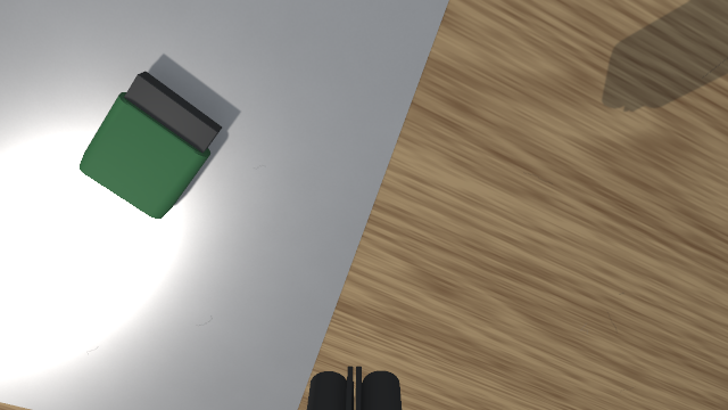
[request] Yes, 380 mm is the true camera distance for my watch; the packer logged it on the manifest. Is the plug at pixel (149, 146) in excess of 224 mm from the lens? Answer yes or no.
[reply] no
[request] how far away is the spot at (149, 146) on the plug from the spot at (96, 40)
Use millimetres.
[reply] about 40 mm
